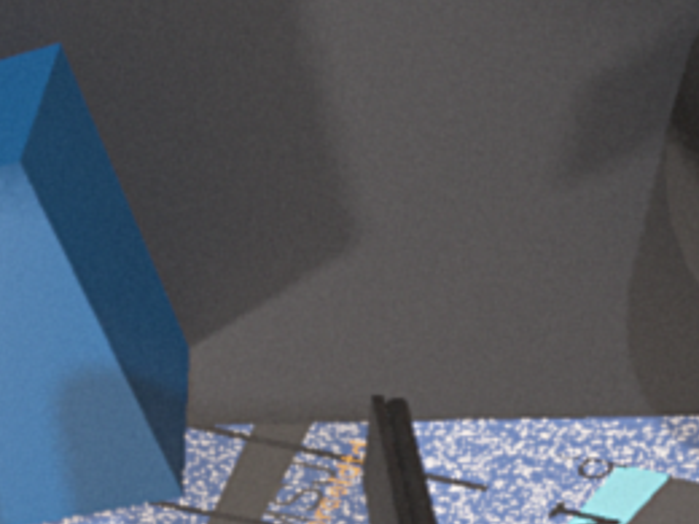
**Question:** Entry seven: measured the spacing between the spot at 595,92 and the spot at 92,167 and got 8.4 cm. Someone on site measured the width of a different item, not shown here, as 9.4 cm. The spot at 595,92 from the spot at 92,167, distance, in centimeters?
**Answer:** 8.4 cm

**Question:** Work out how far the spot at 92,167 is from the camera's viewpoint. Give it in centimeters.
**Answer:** 14.3 cm

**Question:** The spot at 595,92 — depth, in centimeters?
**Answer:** 15.9 cm

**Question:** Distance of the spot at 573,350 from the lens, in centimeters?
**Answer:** 19.4 cm

